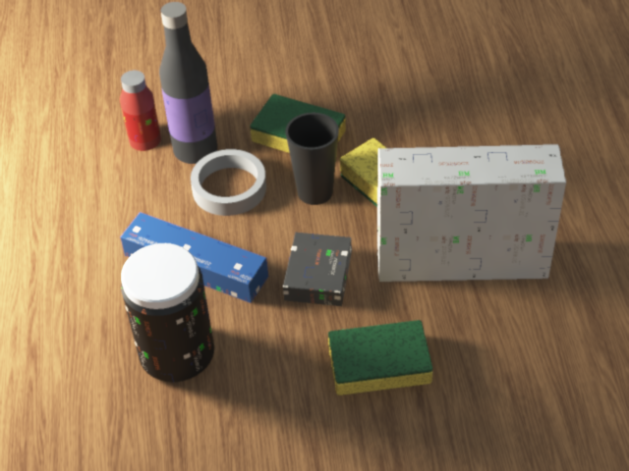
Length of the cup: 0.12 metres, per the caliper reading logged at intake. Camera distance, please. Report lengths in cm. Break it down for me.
True size ≈ 12.0 cm, as given
Edge pixels: (312, 113), (312, 204)
Size in pixels = 204 - 113 = 91 px
Focal length ≈ 1150 px
Depth = focal length * true size / size in pixels = 1150 * 12.0 / 91 = 151.6 cm
